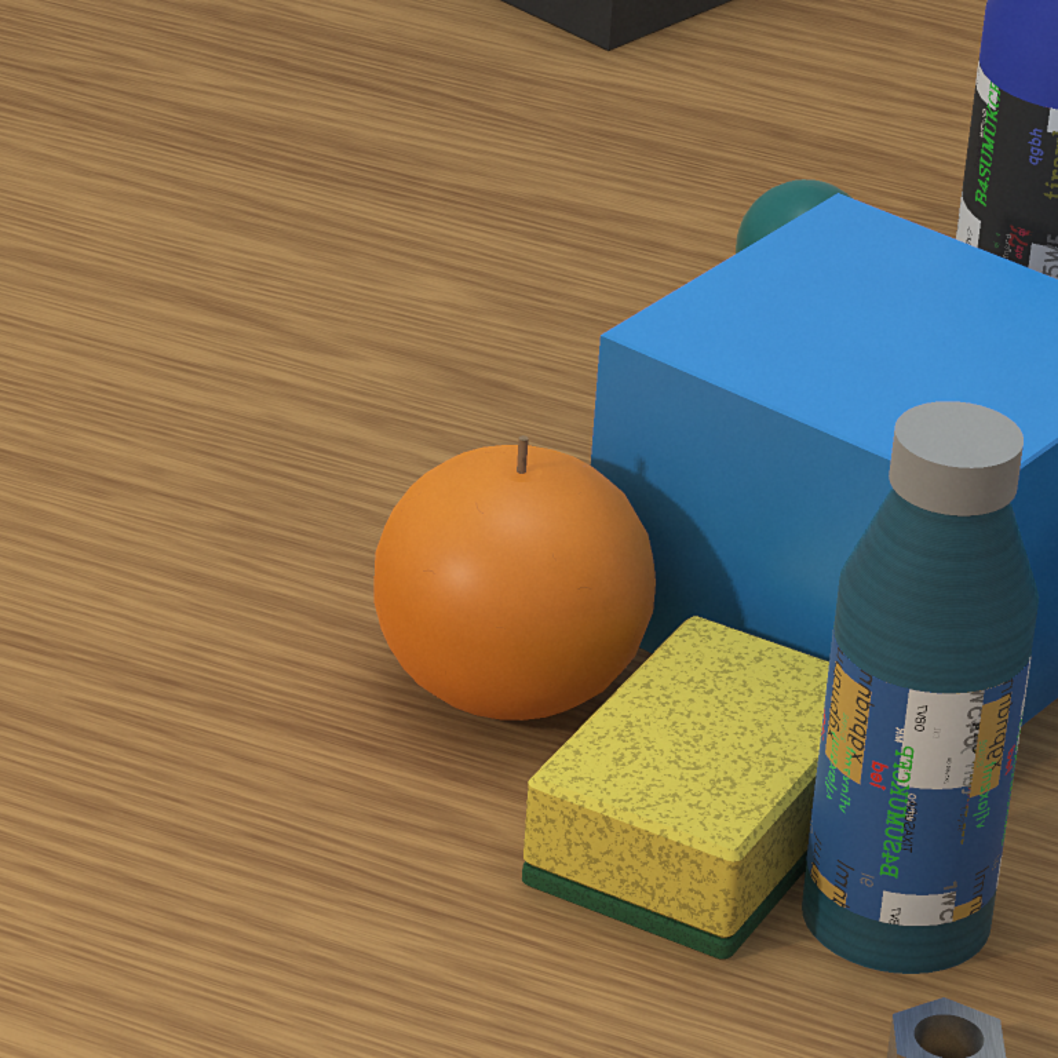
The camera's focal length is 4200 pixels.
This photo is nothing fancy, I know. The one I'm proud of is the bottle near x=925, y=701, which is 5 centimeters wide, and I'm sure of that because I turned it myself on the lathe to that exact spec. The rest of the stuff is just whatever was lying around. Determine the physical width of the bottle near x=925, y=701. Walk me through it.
Real size = 5.0 cm (your figure)
No estimate is needed, so the answer is 5.0 cm.
